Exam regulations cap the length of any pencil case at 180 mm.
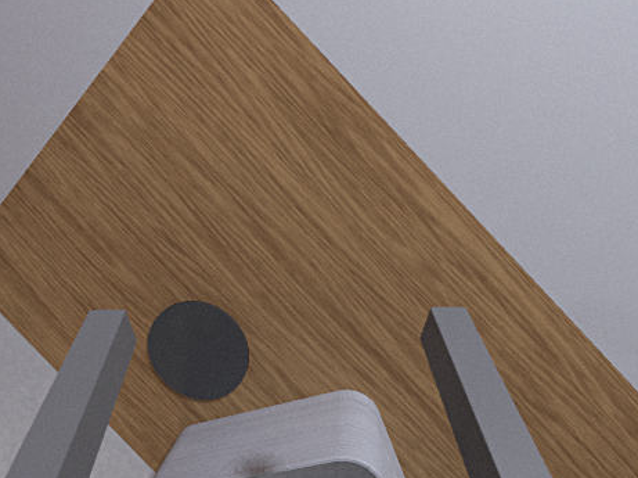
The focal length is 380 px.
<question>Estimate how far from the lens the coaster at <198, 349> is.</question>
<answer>about 315 mm</answer>
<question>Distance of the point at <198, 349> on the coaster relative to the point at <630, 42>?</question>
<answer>about 366 mm</answer>
